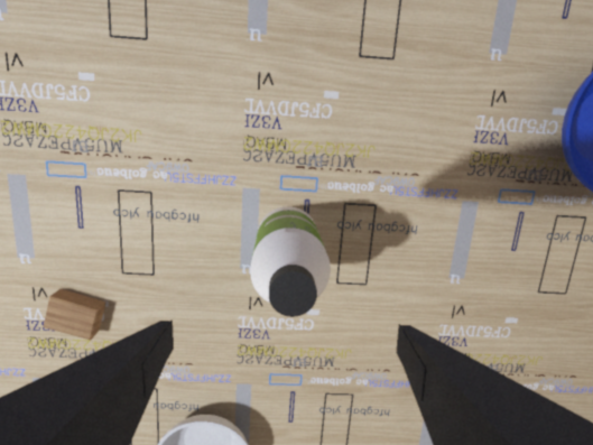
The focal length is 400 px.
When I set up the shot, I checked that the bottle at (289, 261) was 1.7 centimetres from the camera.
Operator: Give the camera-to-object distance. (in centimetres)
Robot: I think there's been a mix-up: it looks like 25.7 centimetres, not 1.7 centimetres.
